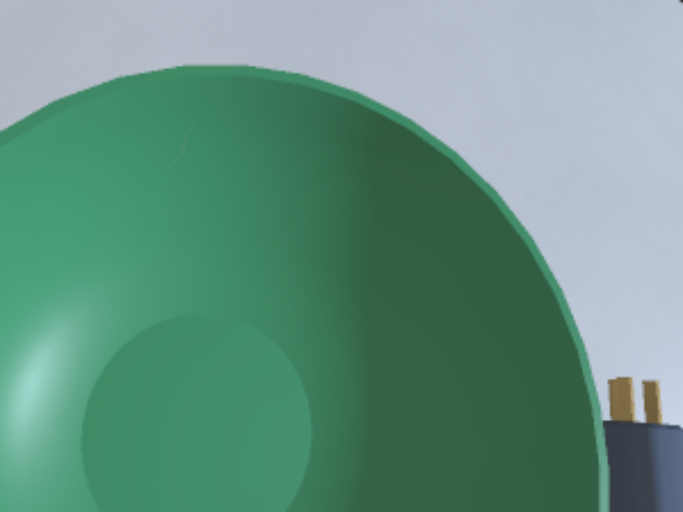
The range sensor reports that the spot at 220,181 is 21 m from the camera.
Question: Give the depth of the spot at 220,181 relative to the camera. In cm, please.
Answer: Roughly 20.8 centimeters. The 21 m figure must have the wrong number or unit.

